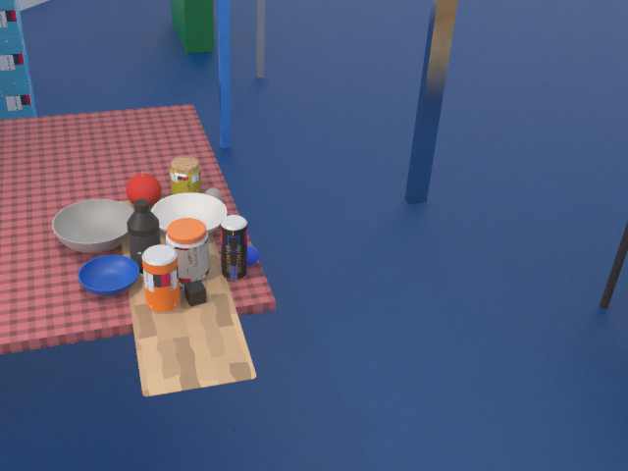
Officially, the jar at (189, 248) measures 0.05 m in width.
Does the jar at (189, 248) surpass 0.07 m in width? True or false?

false

